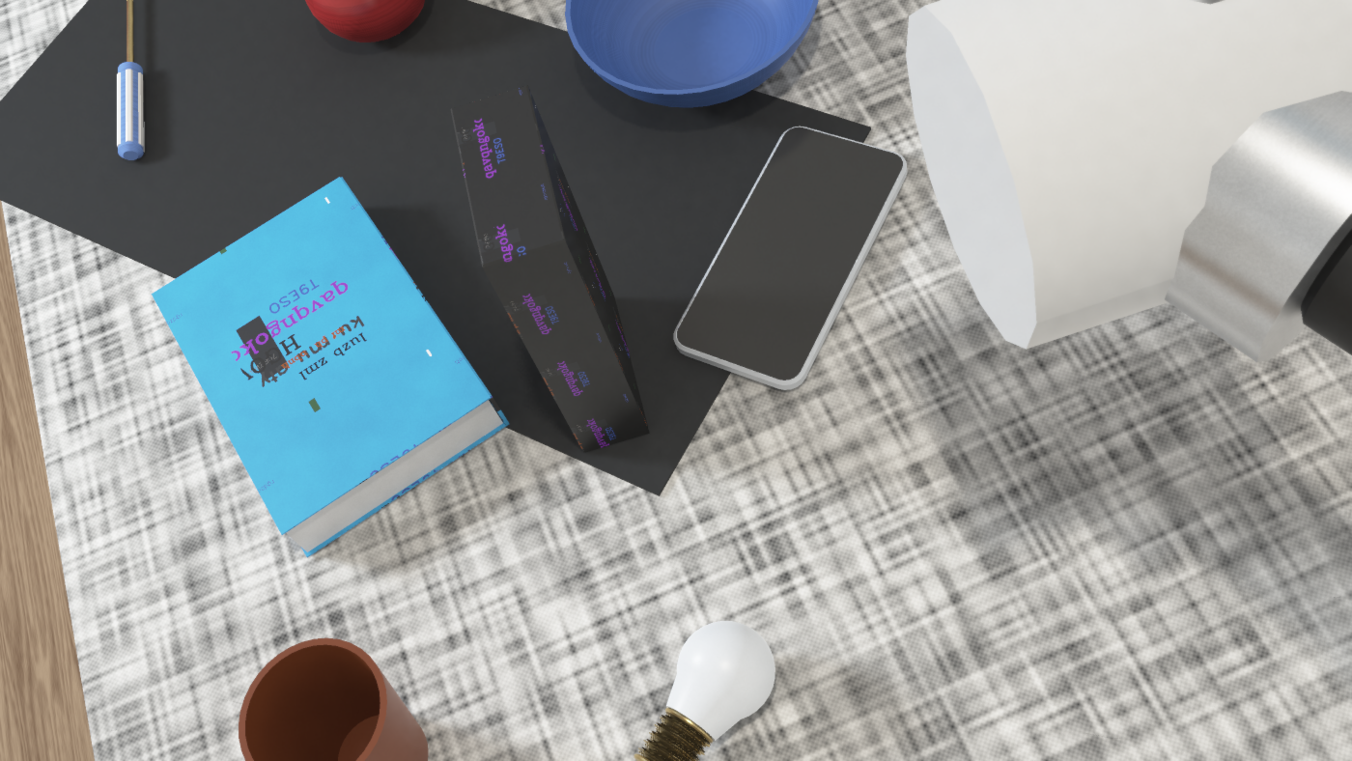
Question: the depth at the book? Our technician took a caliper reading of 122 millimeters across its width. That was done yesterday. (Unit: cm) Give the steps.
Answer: Physical size = 12.2 cm (as stated)
Edges: (224, 429), (423, 297)
Size in the image = sqrt((423 - 224)**2 + (429 - 297)**2) = 239 px
Focal length ~ 1390 px
Depth = focal length * physical size / size in the image = 1390 * 12.2 / 239 = 71.0 cm
